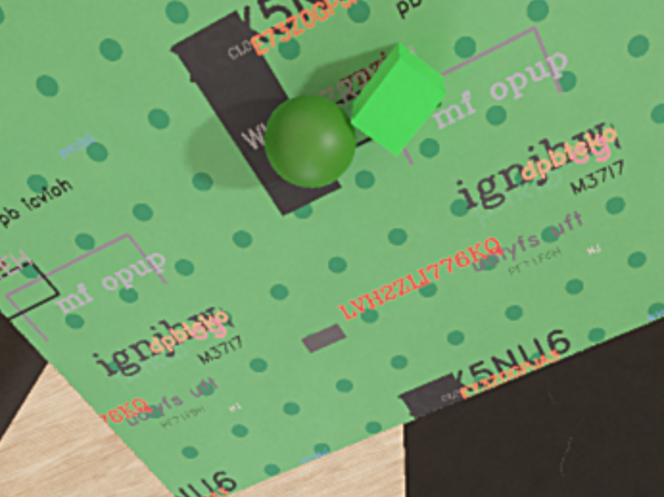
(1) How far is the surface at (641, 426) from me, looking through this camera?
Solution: 790 millimetres
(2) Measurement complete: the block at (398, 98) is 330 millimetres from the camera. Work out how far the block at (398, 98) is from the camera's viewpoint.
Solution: 330 millimetres
